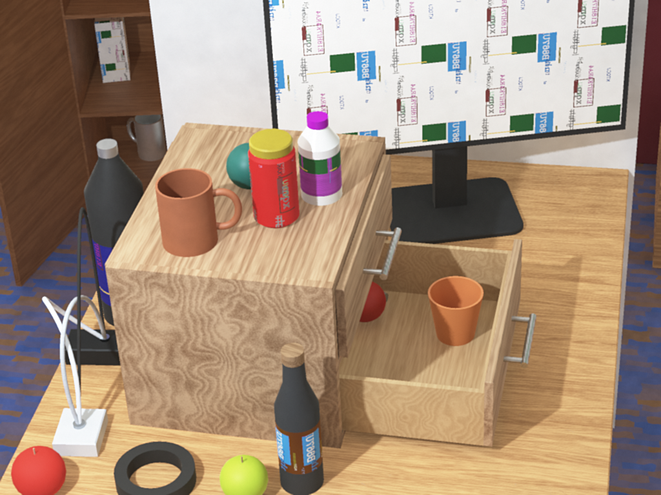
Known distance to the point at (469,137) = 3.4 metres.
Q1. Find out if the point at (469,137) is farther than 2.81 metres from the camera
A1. Yep

